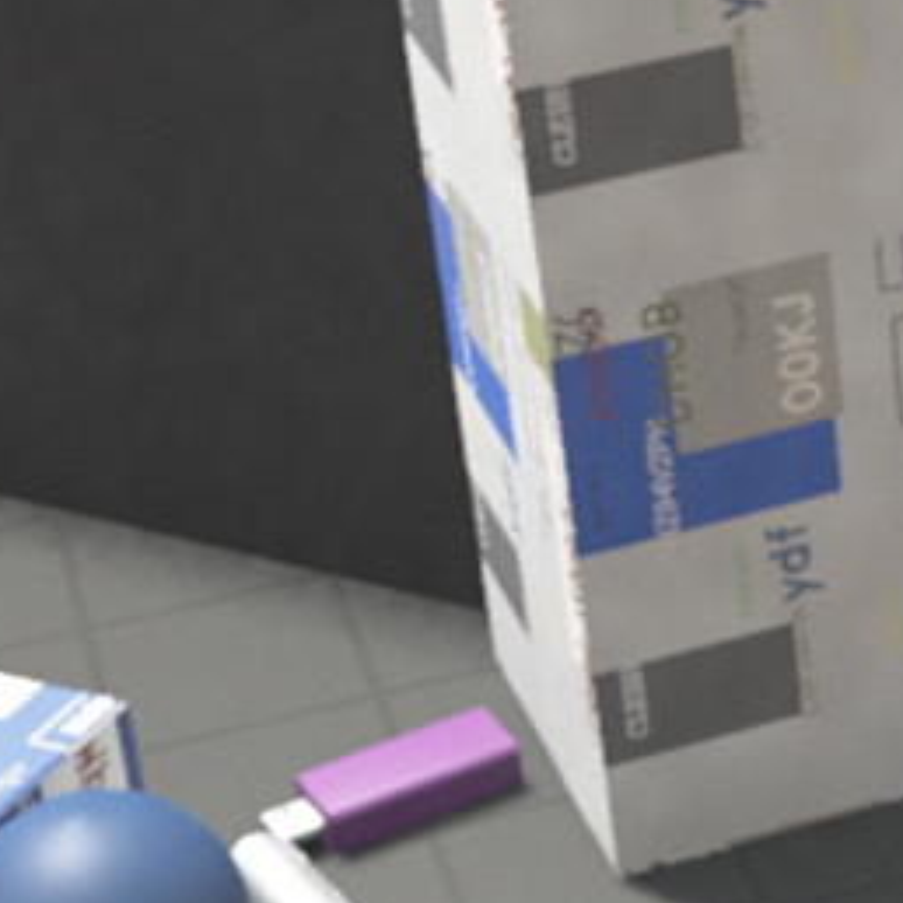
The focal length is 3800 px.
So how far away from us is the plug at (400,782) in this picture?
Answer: 55.2 cm.
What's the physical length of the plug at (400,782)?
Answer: 3.7 cm.
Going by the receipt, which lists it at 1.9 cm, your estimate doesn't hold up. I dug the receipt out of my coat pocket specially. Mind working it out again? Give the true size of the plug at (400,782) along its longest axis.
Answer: 1.9 cm.
